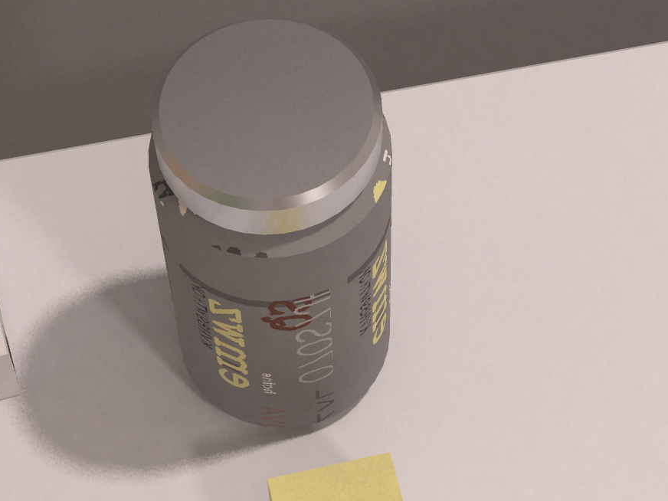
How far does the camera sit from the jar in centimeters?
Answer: The jar sits about 49.1 cm away.
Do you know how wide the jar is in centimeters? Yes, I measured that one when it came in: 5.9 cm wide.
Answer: 5.9 cm
